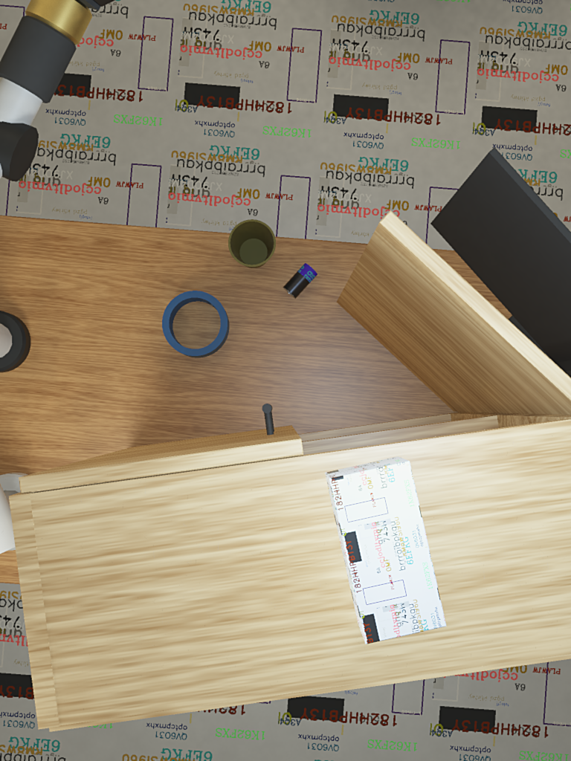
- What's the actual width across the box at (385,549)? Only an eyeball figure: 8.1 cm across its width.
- It's about 6.6 cm across.
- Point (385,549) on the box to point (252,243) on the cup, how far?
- Roughly 76.4 cm in a straight line.
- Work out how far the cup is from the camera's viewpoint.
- The depth is 137.4 cm.
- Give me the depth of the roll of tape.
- The roll of tape sits about 134.2 cm away.
